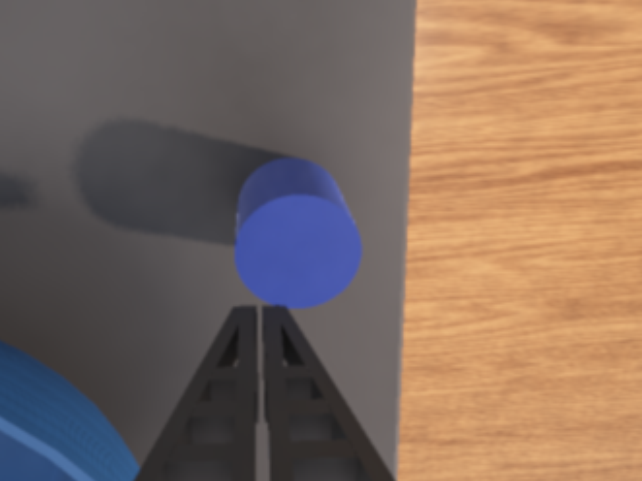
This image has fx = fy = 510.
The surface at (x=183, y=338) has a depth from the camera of 0.167 meters.
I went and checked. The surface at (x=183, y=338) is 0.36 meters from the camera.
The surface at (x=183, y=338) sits 0.36 meters from the camera.
